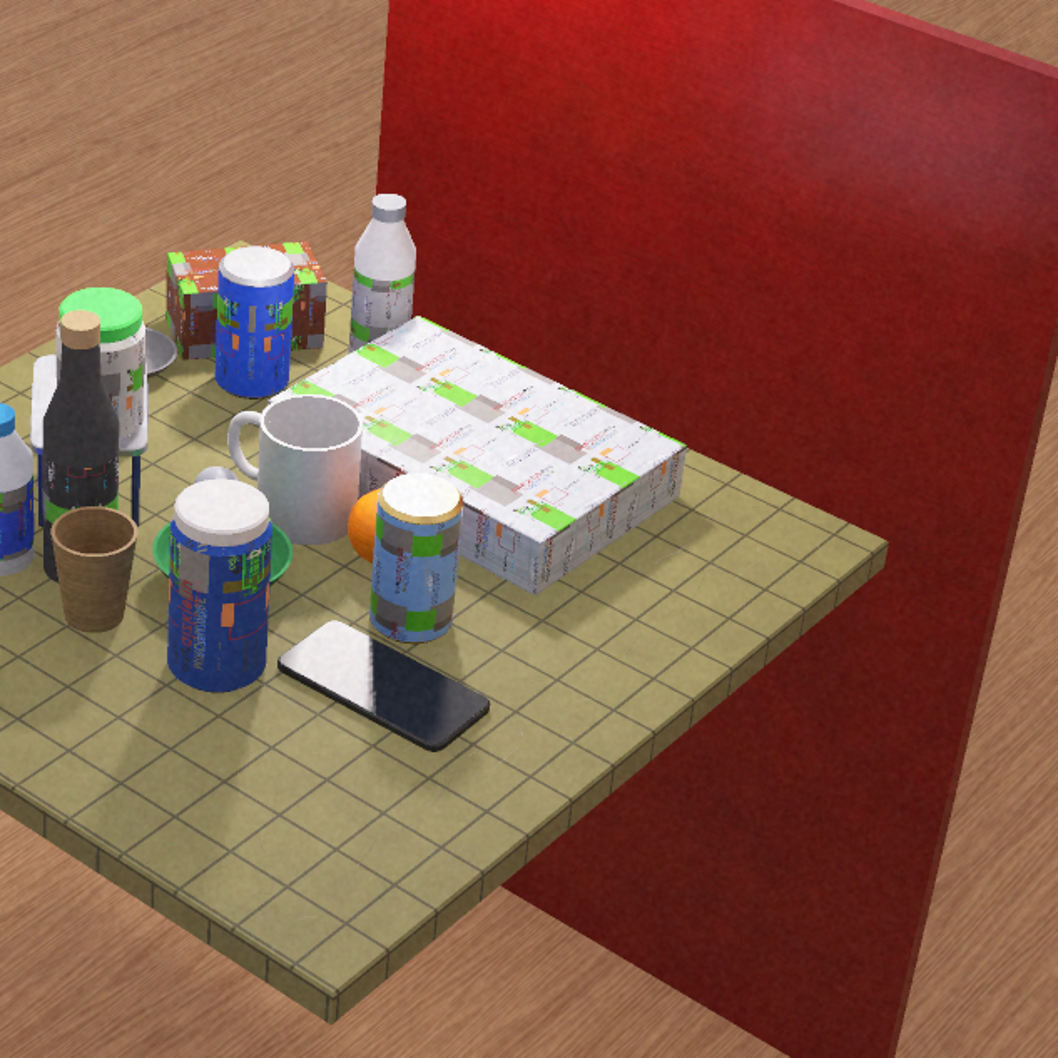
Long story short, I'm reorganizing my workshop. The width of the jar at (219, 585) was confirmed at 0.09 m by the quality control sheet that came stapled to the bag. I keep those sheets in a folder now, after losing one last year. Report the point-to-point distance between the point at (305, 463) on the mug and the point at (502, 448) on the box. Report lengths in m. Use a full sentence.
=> Measured point to point, the point at (305, 463) on the mug and the point at (502, 448) on the box are 0.22 m apart.
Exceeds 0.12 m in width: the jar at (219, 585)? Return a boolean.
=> False
